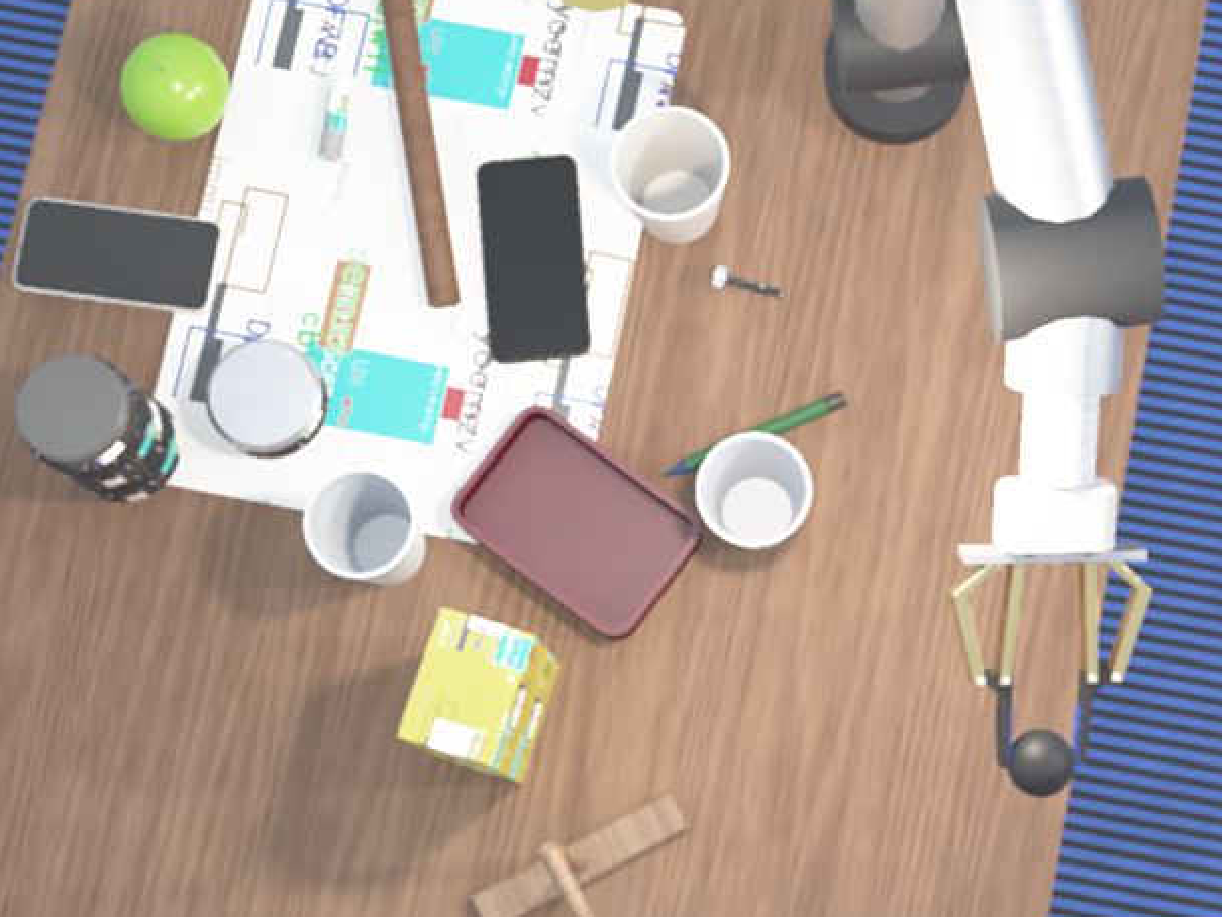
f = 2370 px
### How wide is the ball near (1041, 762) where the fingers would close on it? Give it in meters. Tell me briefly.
Close to 0.04 m.

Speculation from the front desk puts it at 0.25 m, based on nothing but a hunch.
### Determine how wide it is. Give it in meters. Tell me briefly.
Maybe 0.04 m.

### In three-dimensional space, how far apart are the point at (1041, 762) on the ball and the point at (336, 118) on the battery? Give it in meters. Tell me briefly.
Close to 0.78 m.

